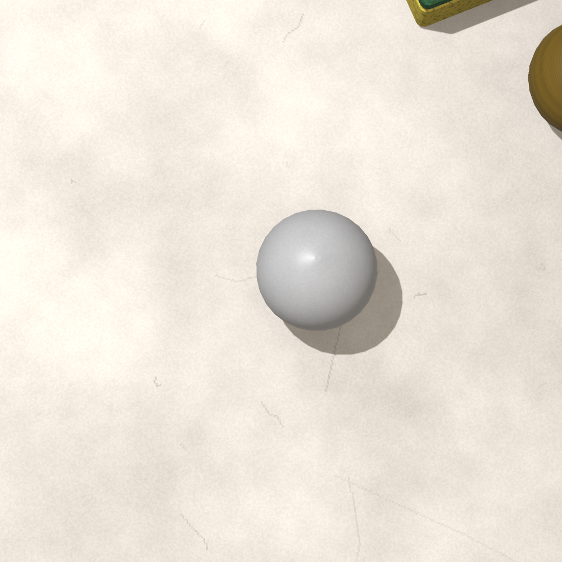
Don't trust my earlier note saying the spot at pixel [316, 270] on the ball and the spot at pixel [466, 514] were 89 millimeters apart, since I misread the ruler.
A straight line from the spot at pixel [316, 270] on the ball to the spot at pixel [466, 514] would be 106 millimeters long.
